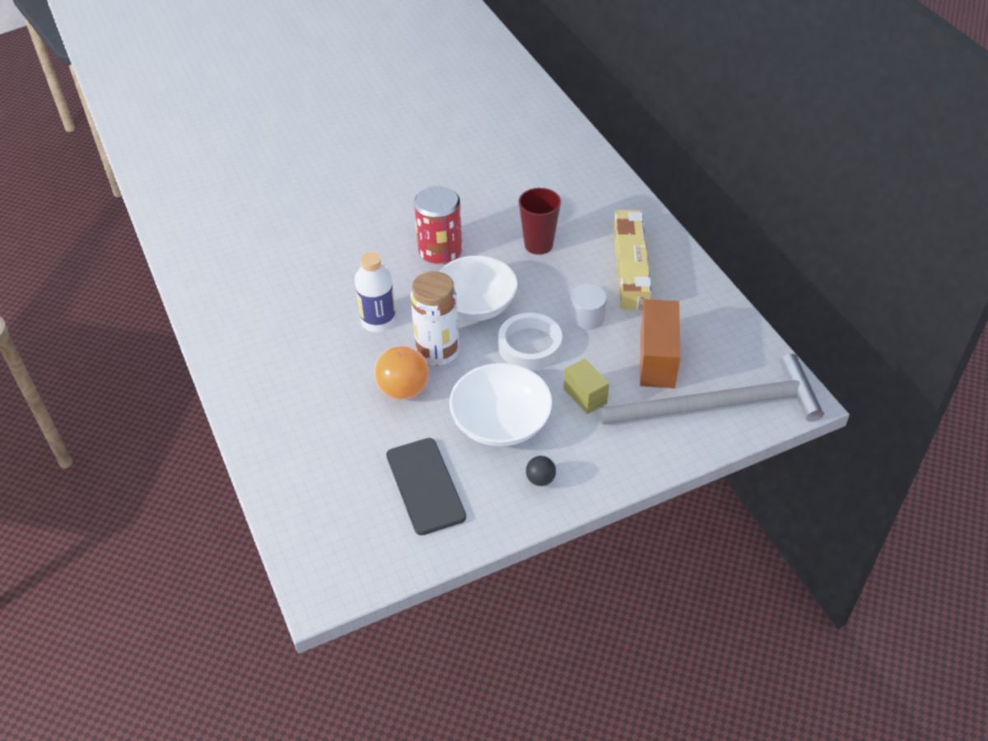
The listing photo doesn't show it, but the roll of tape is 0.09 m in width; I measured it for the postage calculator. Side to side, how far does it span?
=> 0.09 m.
